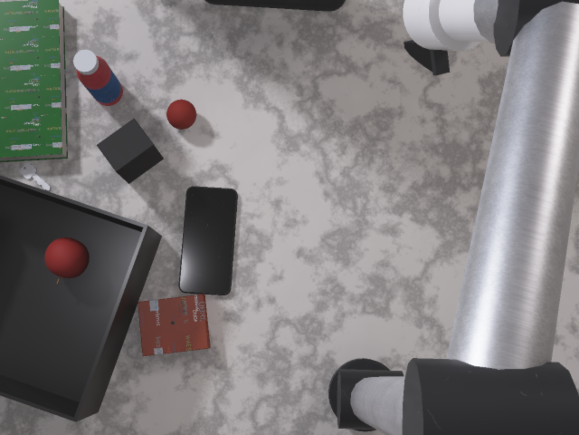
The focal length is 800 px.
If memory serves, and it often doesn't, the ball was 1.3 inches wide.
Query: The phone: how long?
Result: 6 inches
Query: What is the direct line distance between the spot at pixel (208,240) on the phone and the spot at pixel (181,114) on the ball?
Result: 7.2 inches
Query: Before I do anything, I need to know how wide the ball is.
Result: 1.6 inches
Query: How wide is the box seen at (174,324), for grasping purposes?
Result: 3.7 inches
